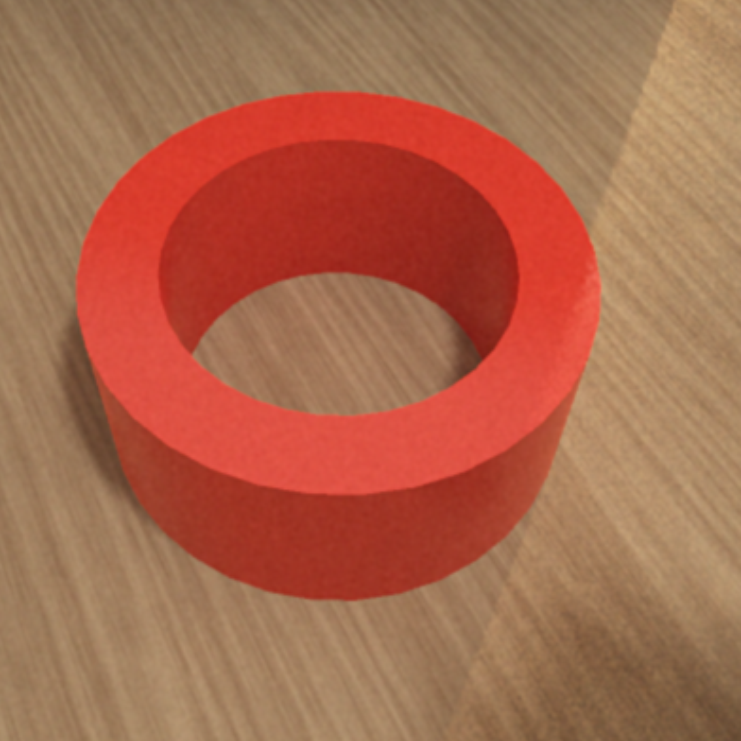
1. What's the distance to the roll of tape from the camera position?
Around 268 millimeters.
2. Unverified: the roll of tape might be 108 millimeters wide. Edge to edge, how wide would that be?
106 millimeters wide.
